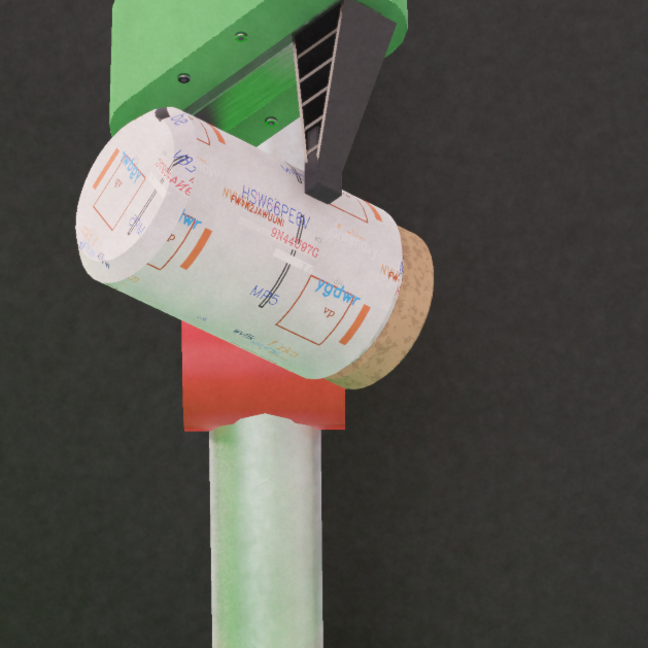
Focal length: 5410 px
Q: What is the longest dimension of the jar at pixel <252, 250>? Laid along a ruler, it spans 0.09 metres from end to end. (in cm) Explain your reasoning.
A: Real size ≈ 9.0 cm (as stated)
Answer: 9.0 cm
